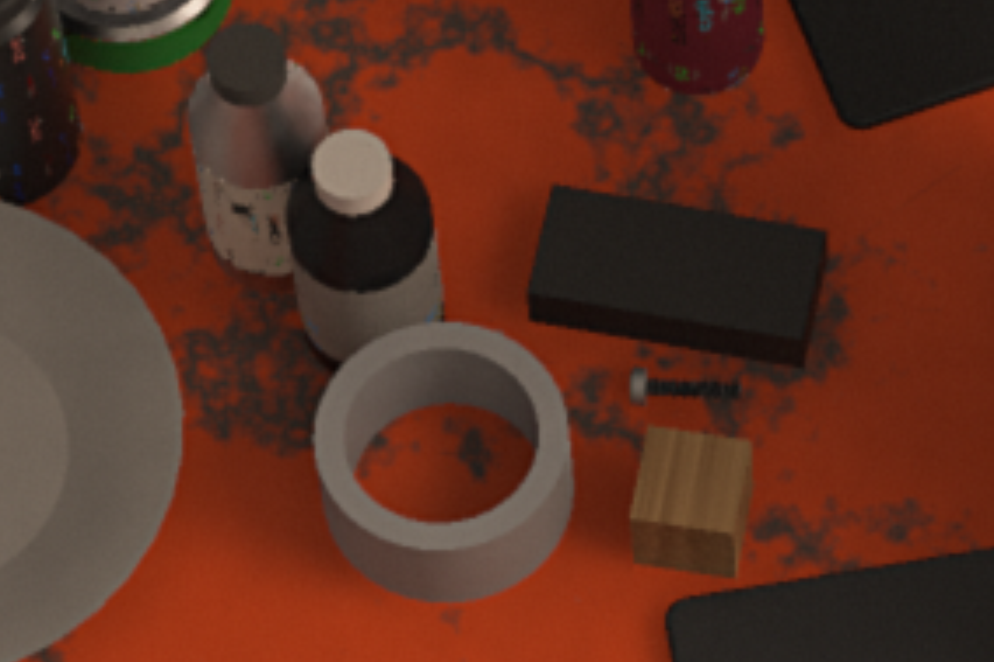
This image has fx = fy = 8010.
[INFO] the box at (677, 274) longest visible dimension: 0.11 meters
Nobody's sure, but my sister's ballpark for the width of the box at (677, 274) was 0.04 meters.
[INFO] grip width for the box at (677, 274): 0.06 meters
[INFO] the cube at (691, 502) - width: 0.04 meters
